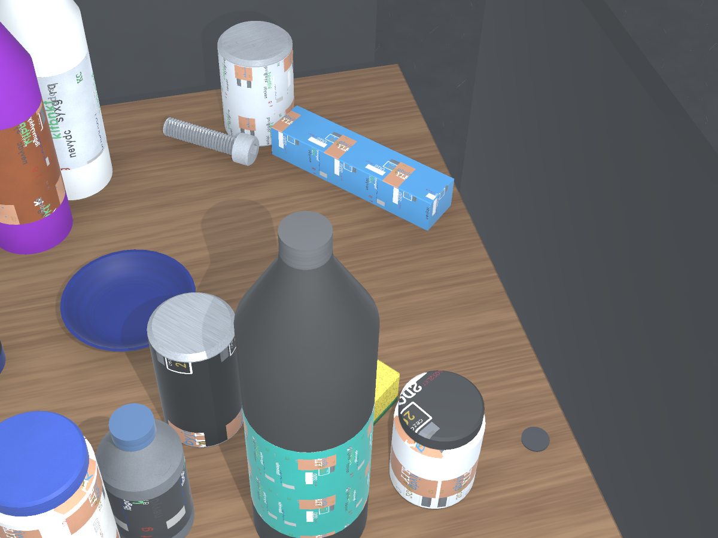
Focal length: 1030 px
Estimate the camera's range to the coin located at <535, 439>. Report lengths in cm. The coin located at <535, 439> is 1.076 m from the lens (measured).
107.6cm
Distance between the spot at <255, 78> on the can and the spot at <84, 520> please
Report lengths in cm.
about 63.1cm
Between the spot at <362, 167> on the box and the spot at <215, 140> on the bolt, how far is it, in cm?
about 20.5cm
